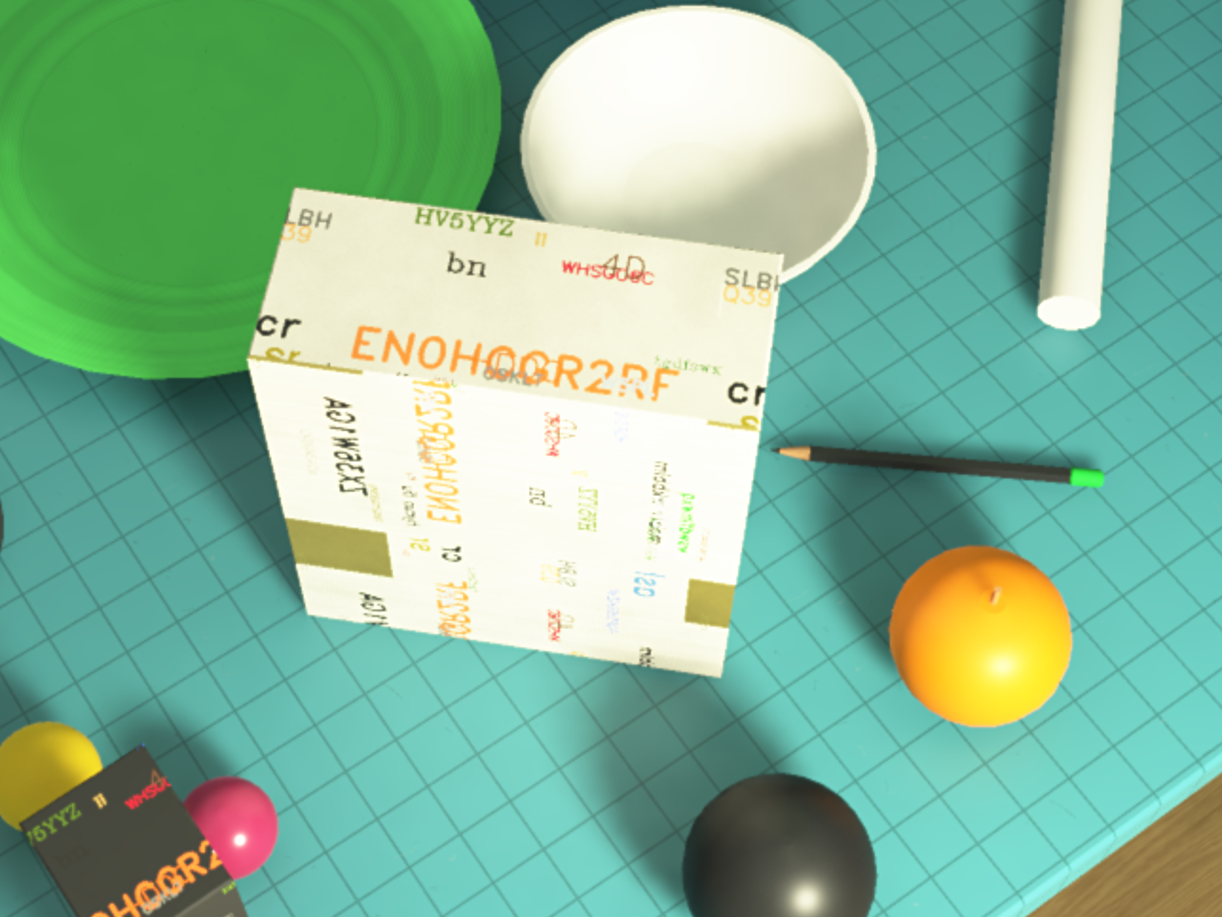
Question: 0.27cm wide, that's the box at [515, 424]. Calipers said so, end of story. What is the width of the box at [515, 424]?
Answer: It looks closer to 15.8cm, so I'd double-check that 0.27cm.

